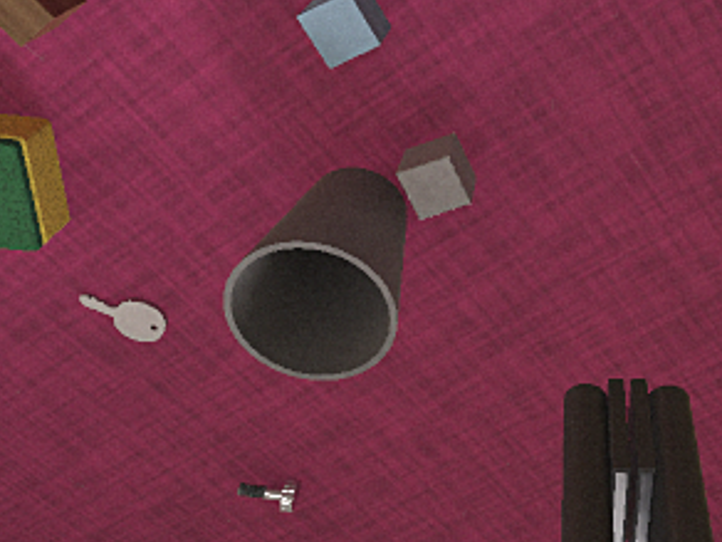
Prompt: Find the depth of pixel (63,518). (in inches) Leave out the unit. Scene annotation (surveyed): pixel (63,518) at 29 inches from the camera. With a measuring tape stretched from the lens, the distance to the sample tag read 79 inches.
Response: 29

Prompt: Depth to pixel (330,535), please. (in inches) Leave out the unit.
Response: 27.4

